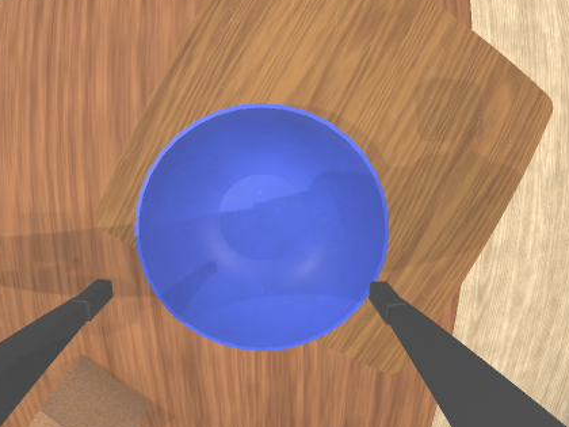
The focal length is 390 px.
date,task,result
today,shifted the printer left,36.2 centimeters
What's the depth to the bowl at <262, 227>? 33 centimeters
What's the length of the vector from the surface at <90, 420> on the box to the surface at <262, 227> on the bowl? 23.6 centimeters
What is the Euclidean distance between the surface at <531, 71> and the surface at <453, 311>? 96.4 centimeters
